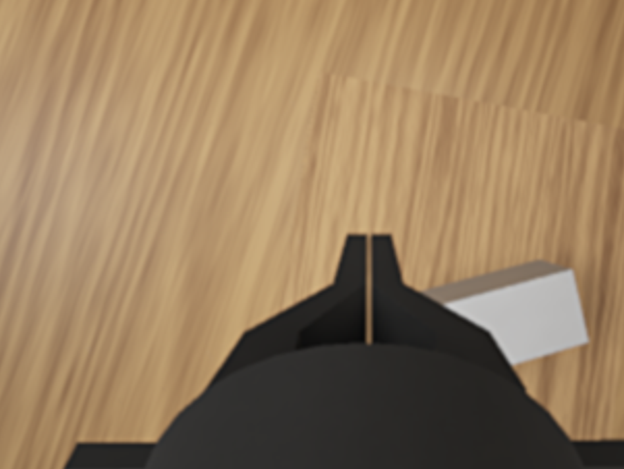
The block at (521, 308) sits 15.3 inches from the camera.
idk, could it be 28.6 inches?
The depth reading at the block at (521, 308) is 15.3 inches.
